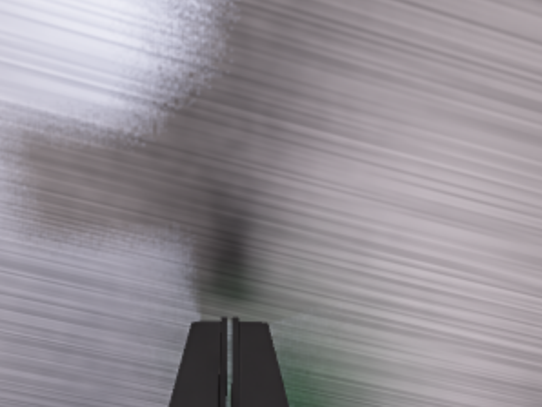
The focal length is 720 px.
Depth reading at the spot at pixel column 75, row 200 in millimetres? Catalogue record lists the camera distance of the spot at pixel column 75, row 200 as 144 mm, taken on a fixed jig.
144 mm.

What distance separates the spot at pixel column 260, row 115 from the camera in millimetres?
132 mm.

